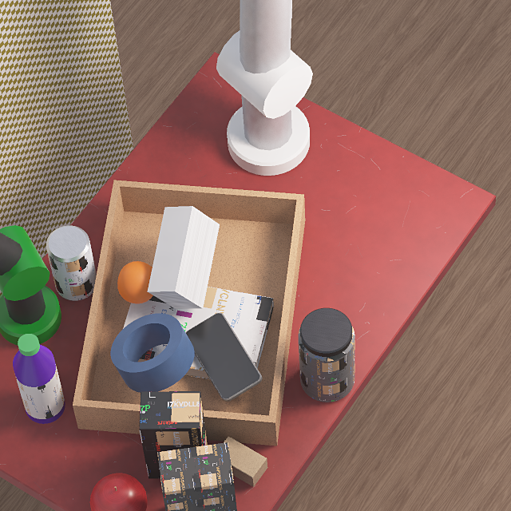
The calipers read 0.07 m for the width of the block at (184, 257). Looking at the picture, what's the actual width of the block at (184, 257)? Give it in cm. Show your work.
Actual size ≈ 7.0 cm (from the question)
No estimate is needed, so the answer is 7.0 cm.
